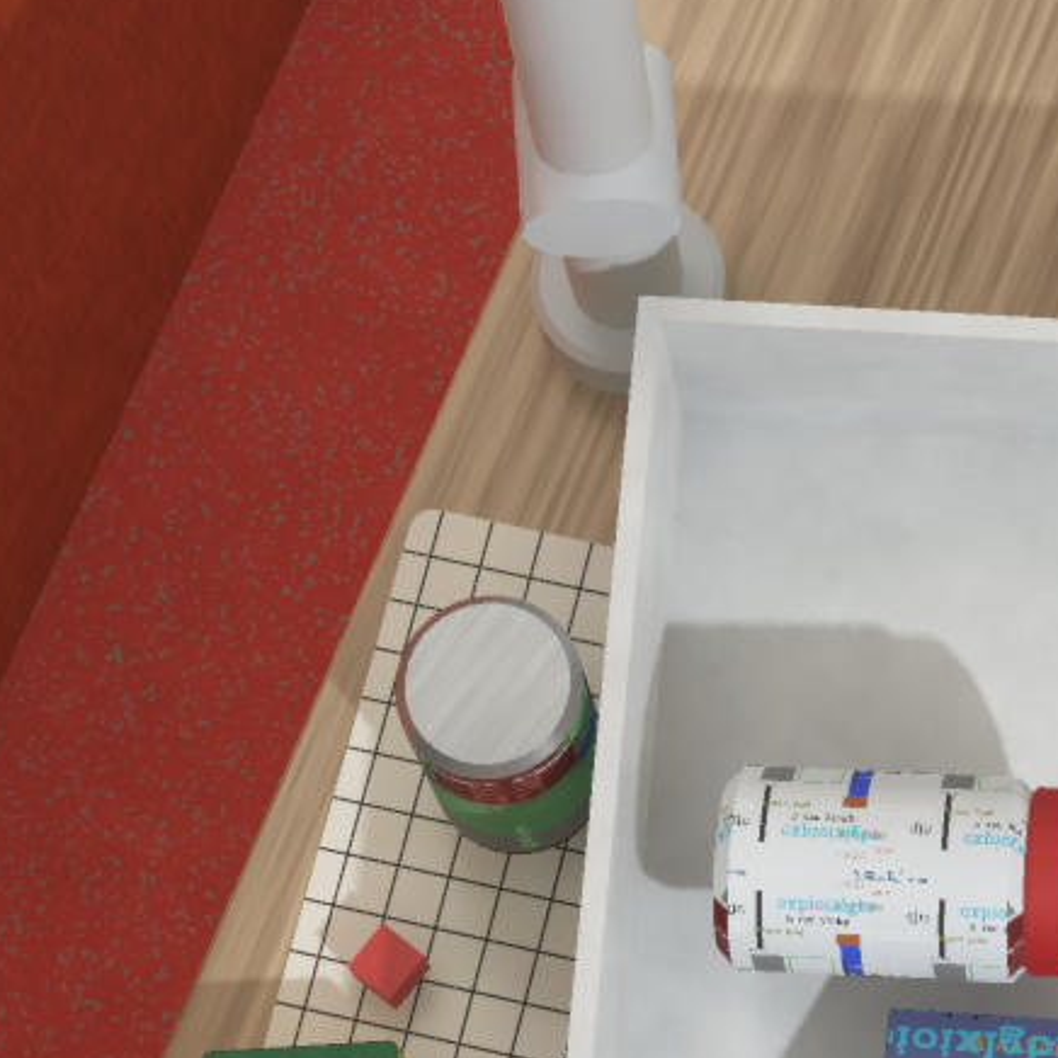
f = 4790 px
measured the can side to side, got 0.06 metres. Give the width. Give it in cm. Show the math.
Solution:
True span ≈ 6.0 cm (from the question)
Answer: 6.0 cm
